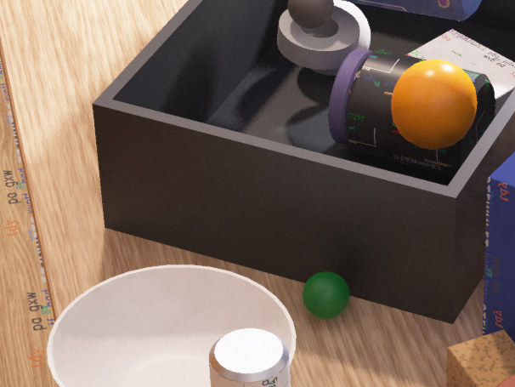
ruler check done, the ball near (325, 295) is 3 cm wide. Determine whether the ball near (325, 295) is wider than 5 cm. no
